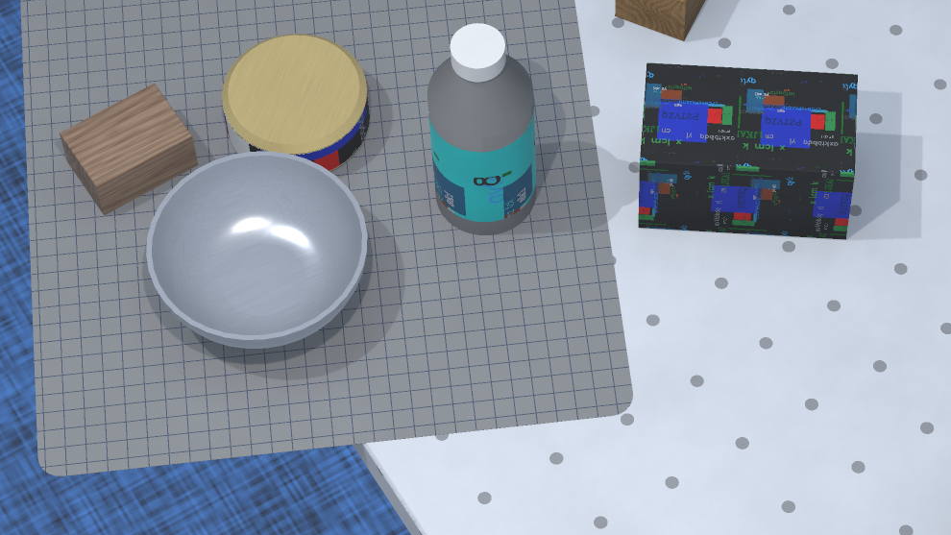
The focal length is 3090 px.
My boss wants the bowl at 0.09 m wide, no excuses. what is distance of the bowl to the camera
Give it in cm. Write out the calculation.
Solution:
Real size ≈ 12.4 cm
Endpoints: (147, 249), (366, 249)
Apparent size = 366 − 147 = 219 px
Depth = focal length × real size ÷ apparent size = 3090 × 12.4 ÷ 219 = 175.0 cm
